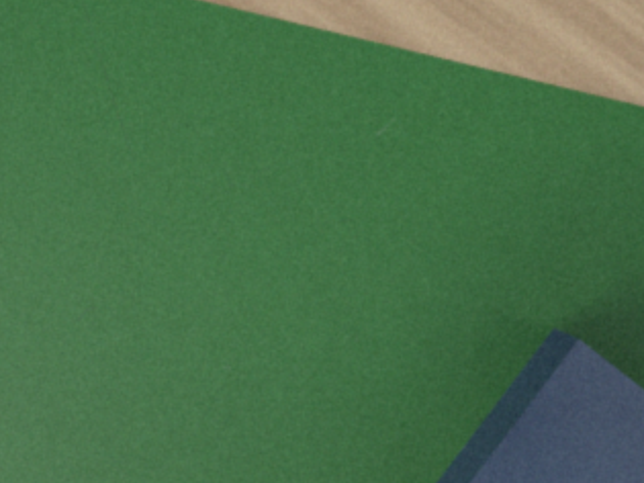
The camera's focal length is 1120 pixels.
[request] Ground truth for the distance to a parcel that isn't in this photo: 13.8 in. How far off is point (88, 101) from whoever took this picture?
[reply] 9.7 in
